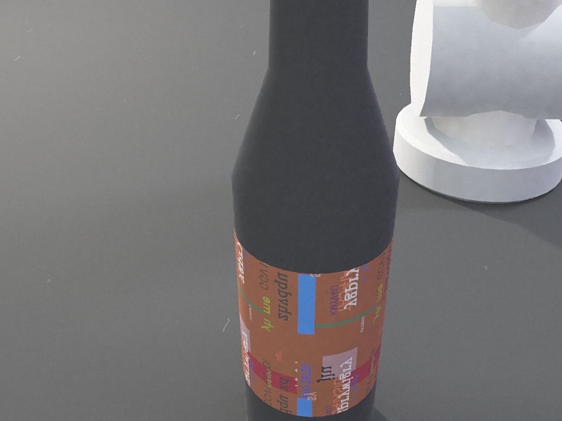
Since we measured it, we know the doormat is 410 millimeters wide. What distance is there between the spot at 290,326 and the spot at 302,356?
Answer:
Approx. 15 millimeters.
